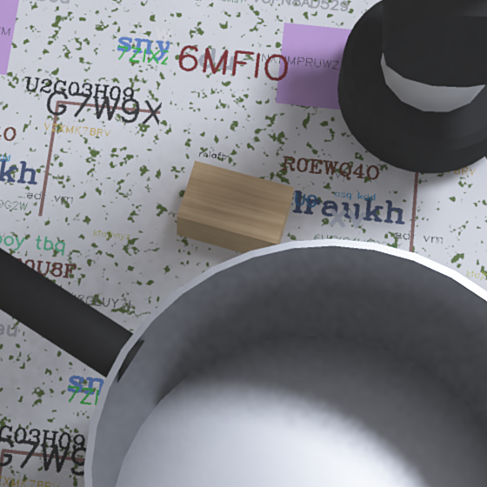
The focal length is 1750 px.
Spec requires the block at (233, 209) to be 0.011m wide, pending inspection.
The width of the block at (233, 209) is 0.05m.
